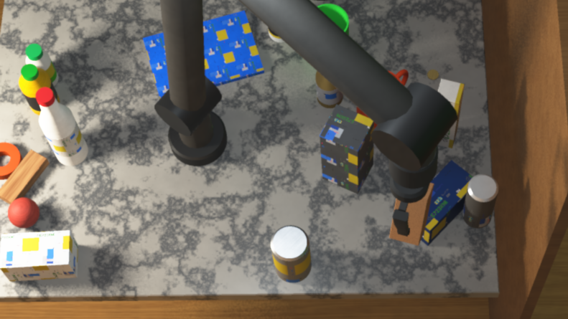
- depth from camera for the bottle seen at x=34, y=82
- 7.6 feet, roughly.
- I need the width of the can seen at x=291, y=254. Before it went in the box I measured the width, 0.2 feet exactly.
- Based on your figure, 0.2 feet.
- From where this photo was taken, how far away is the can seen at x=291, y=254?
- Depth: 6.8 feet.
